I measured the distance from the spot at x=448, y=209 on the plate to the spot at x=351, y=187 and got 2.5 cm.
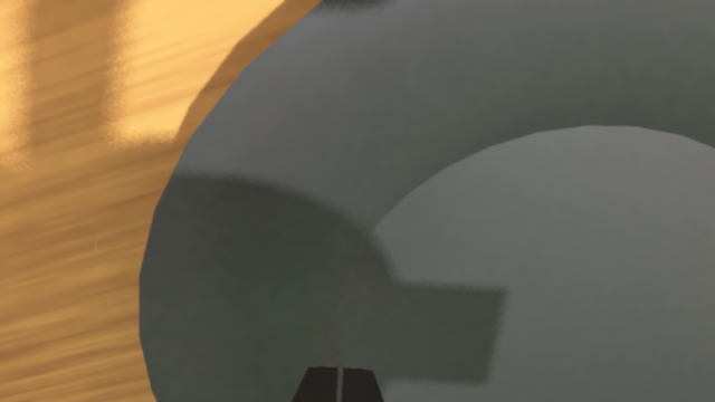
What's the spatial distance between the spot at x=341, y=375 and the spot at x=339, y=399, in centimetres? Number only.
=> 0.8
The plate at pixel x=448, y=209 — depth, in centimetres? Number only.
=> 13.6
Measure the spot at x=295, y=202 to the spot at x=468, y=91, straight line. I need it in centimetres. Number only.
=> 4.3
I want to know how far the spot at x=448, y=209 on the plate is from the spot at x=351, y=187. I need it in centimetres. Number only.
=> 2.5
